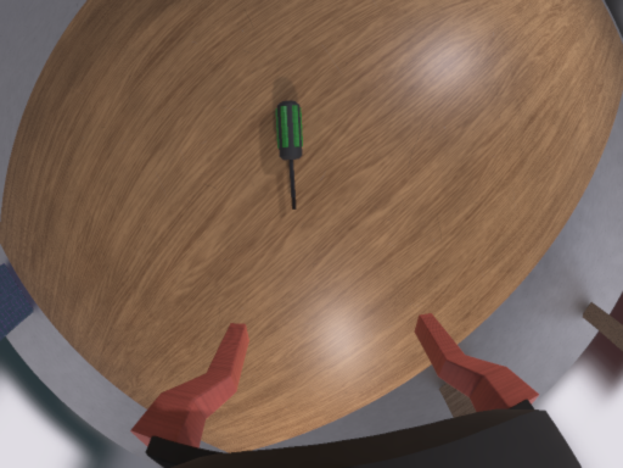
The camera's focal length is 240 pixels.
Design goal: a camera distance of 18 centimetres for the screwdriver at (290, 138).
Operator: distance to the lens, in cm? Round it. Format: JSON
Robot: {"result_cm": 17}
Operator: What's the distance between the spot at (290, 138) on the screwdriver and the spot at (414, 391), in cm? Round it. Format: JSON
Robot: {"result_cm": 168}
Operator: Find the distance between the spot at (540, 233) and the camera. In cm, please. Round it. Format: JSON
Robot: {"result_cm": 23}
